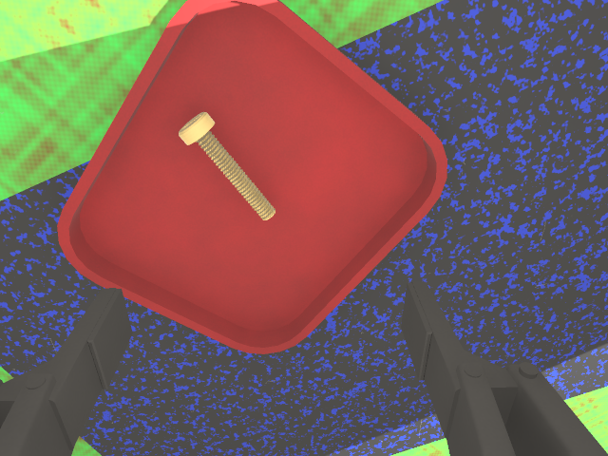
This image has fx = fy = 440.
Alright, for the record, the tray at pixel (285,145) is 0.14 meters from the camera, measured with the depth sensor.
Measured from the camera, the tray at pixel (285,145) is 0.14 meters away.
